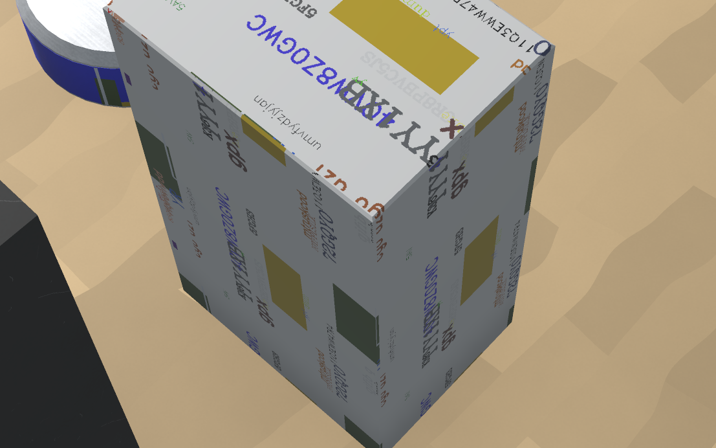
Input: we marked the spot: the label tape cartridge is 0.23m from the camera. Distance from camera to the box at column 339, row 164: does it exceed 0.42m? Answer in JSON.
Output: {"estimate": false}
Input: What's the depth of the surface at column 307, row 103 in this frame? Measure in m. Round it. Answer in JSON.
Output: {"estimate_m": 0.37}
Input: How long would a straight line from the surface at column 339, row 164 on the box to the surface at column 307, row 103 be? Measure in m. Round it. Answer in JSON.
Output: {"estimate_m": 0.02}
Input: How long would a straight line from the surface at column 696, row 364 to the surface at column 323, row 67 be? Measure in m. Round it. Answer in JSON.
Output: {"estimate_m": 0.21}
